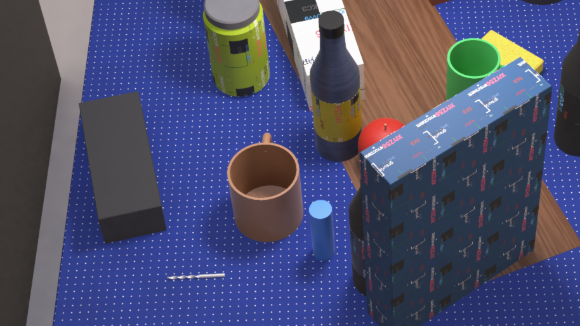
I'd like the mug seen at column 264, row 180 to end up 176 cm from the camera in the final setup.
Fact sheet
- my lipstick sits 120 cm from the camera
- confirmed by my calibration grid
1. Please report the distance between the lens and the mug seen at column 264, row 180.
About 181 cm.
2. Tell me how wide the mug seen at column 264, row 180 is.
About 8 cm.
